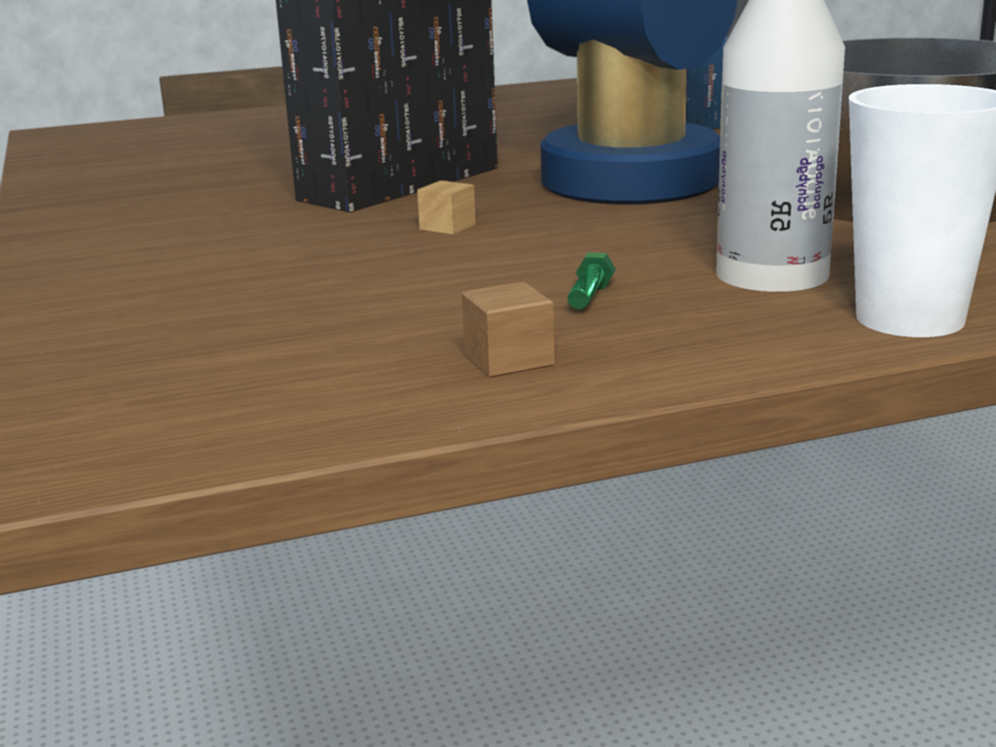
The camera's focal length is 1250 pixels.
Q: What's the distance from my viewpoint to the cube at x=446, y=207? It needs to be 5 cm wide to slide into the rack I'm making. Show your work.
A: Physical span: about 3.7 cm
Endpoints: (419, 208), (474, 206)
Span in the image = sqrt((474 - 419)^2 + (208 - 206)^2) = 55 px
Distance = focal length * physical span / span in the image = 1250 * 3.7 / 55 = 84.1 cm
